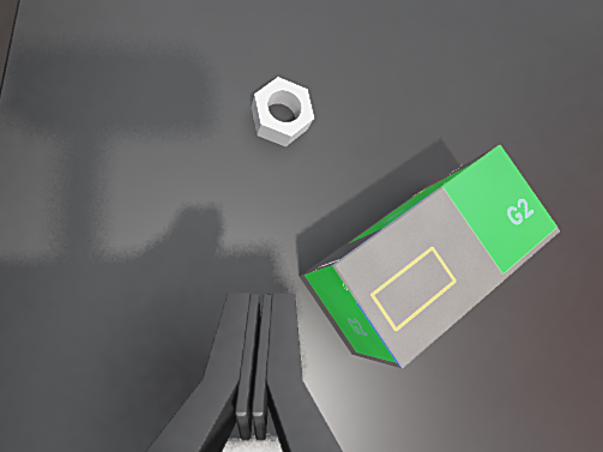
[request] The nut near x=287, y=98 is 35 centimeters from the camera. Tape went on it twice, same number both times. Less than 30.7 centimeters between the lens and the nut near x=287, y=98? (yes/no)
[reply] no
